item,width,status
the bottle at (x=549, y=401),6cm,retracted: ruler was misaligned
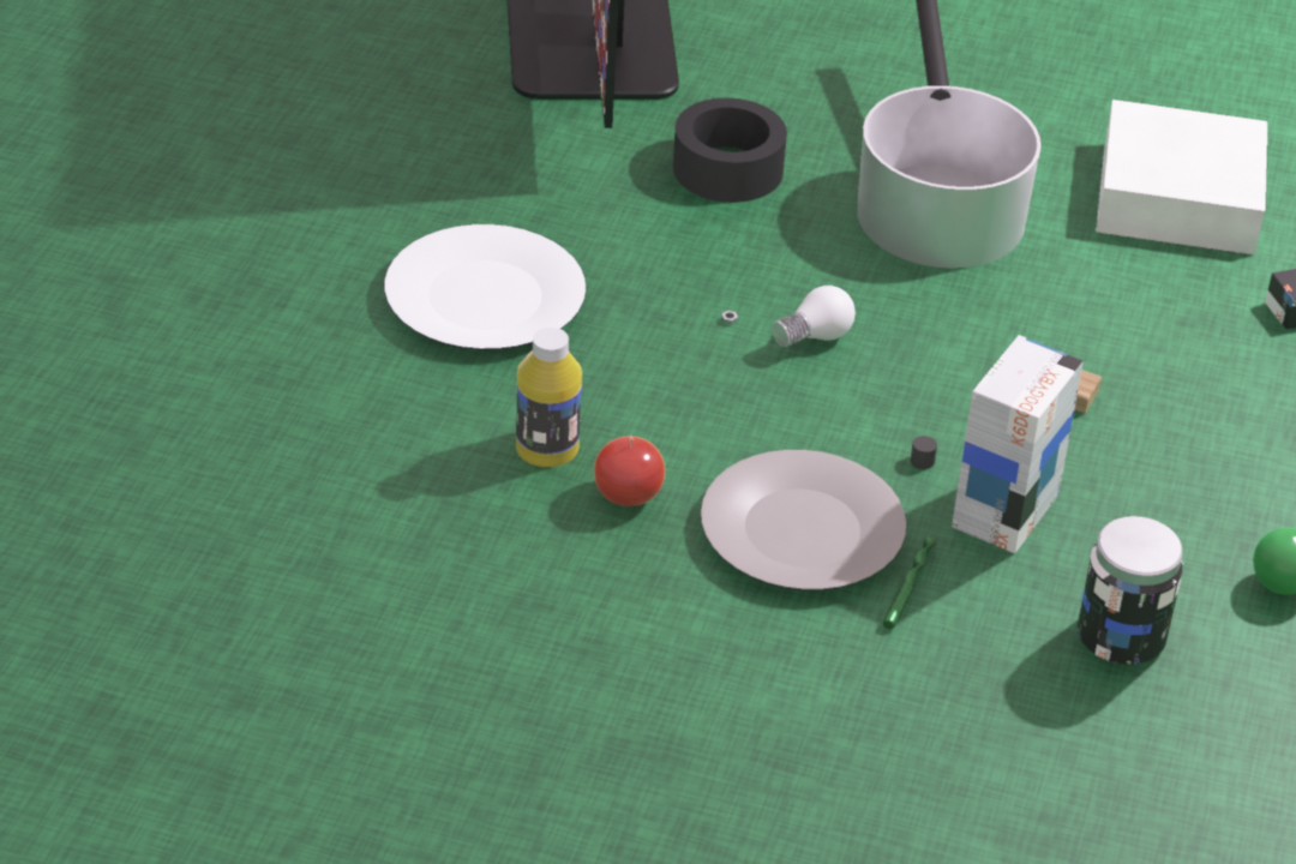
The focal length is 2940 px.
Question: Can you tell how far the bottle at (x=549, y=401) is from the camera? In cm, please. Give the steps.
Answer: Real span ≈ 5.3 cm
Edge pixels: (518, 396), (580, 398)
Span in the image = √((580 - 518)² + (398 - 396)²) = 62 px
Distance = focal length · real span / span in the image = 2940 · 5.3 / 62 = 251.3 cm
